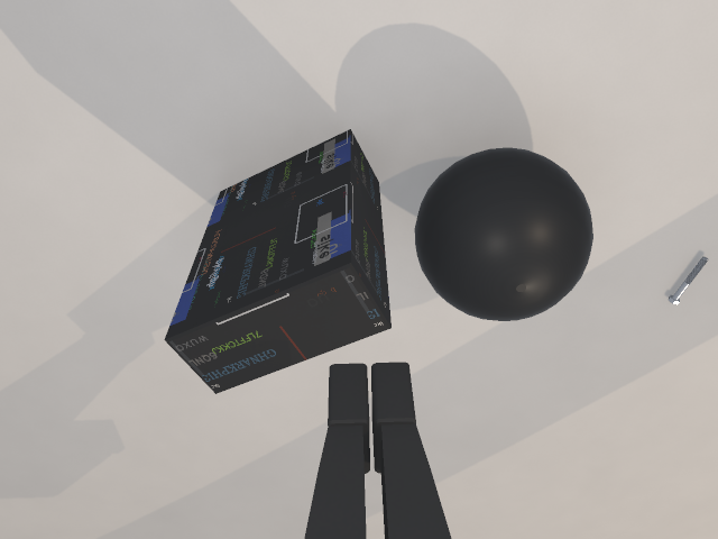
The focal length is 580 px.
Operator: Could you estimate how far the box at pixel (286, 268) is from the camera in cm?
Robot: 17.1
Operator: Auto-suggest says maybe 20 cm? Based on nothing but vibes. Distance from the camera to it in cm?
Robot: 17.1
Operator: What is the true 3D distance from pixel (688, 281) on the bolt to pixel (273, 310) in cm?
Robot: 21.3
